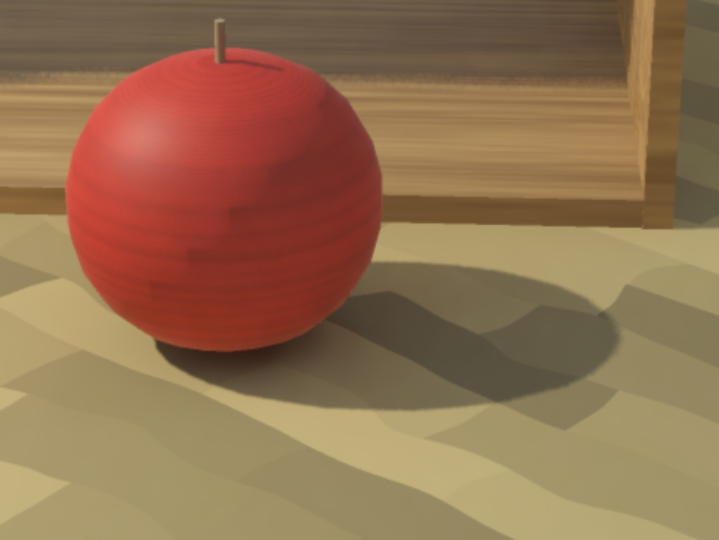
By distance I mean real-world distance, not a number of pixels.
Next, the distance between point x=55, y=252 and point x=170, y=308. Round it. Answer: 9 cm.
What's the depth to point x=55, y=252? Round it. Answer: 59 cm.
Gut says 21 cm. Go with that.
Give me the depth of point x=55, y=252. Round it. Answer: 59 cm.
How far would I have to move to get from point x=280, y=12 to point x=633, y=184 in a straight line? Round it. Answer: 18 cm.
